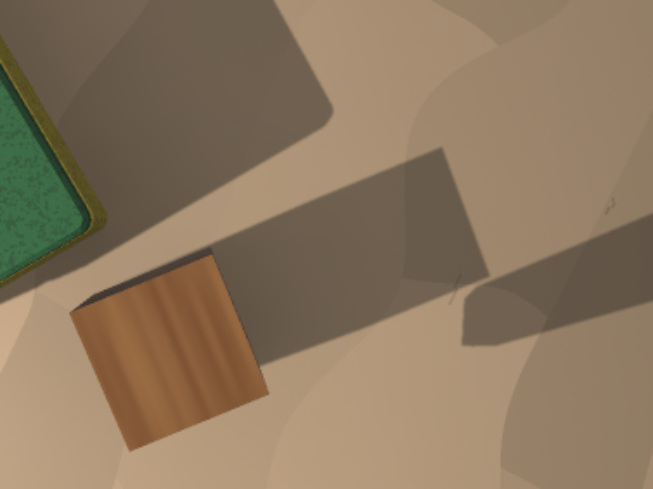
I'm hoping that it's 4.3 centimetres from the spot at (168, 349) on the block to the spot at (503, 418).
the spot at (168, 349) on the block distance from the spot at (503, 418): 8.9 centimetres
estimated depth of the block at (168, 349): 13.6 centimetres
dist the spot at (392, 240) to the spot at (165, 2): 7.7 centimetres
